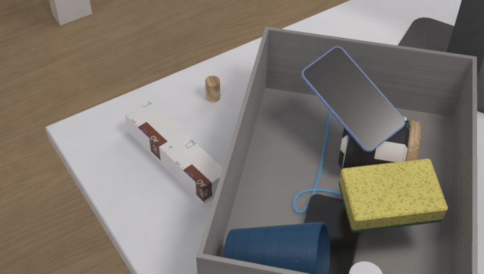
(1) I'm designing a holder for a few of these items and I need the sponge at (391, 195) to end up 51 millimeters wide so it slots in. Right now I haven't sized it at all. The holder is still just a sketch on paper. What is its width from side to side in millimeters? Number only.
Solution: 78
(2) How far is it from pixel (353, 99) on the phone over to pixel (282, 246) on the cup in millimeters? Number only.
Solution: 240
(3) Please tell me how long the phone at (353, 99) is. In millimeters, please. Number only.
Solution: 143
